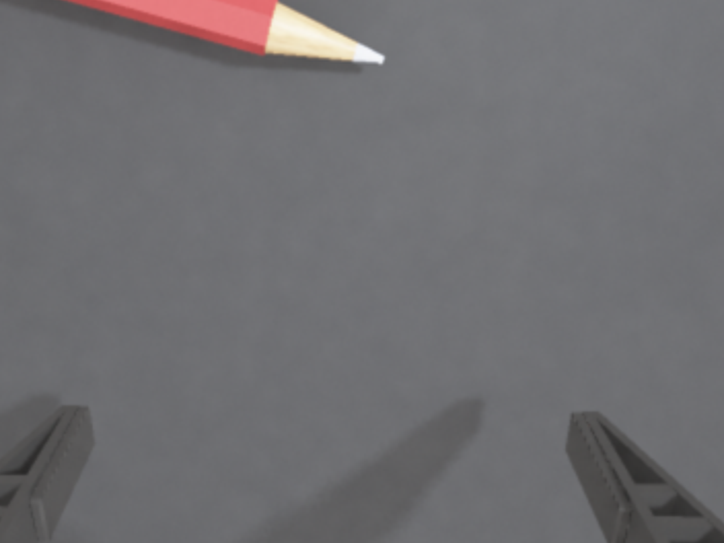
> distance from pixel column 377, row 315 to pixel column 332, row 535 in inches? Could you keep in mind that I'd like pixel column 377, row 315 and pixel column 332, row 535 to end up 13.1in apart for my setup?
approx. 2.9in
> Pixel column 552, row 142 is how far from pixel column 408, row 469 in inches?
approx. 3.7in
